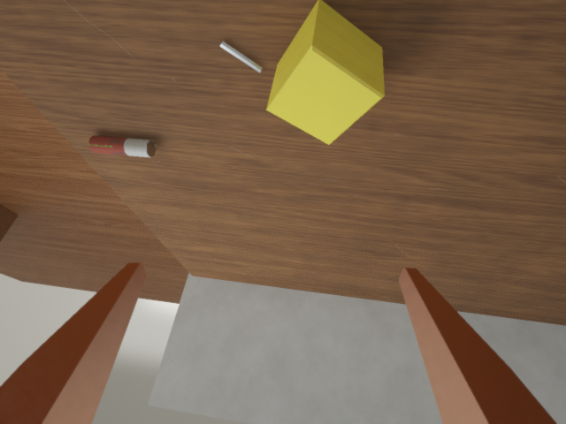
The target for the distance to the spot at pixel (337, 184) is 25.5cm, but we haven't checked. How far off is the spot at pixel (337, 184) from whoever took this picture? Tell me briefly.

The distance from the camera to the spot at pixel (337, 184) is 33.2cm.

